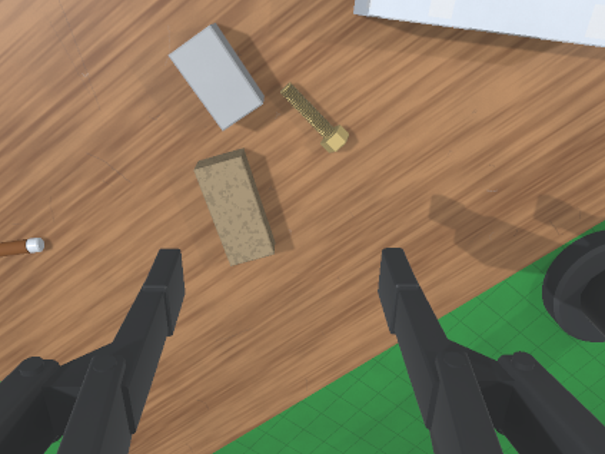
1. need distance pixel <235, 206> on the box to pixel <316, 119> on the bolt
8 centimeters
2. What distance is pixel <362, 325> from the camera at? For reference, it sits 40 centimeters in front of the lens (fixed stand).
40 centimeters
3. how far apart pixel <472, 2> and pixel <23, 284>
35 centimeters
